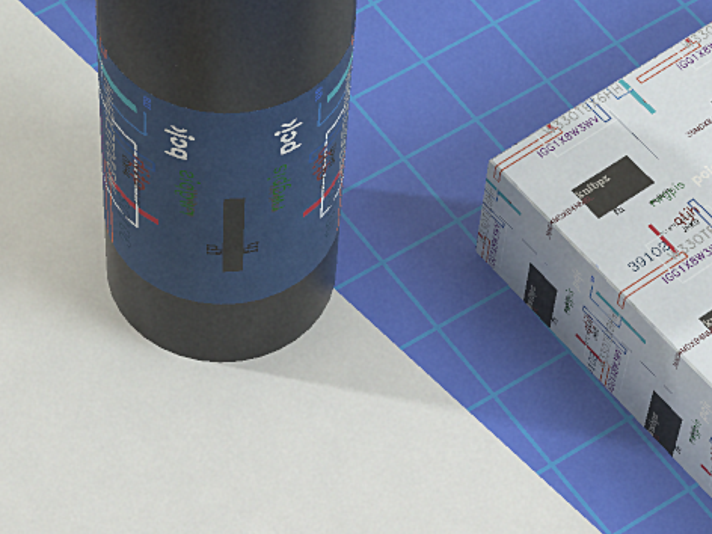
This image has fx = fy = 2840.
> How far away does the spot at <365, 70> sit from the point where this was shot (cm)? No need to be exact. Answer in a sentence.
The camera sees the spot at <365, 70> at a depth of 114 cm.
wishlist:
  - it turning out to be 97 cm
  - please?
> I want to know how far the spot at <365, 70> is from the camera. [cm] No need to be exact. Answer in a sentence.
The spot at <365, 70> is at a depth of 114 cm.
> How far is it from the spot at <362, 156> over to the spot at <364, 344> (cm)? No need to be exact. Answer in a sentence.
As the crow flies, the spot at <362, 156> to the spot at <364, 344> is 9 cm.
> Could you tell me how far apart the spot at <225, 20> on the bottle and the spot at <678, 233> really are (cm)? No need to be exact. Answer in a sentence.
Going straight from the spot at <225, 20> on the bottle to the spot at <678, 233> covers 22 cm.
